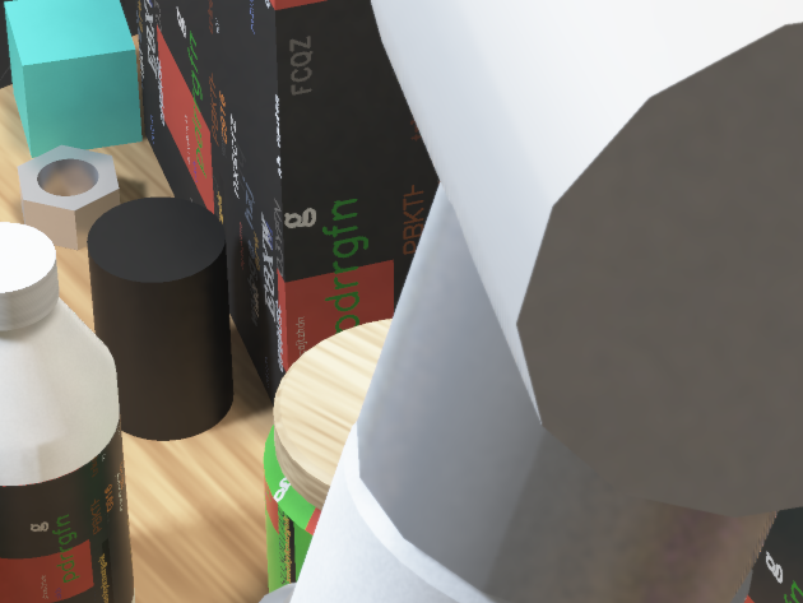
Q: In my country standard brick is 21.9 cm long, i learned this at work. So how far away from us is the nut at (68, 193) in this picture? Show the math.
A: True size ≈ 3.2 cm
Edges: (22, 202), (118, 192)
Size in the image = sqrt((118 - 22)^2 + (202 - 192)^2) = 97 px
Focal length ≈ 3290 px
Distance from the camera = focal length * true size / size in the image = 3290 * 3.2 / 97 = 108.5 cm
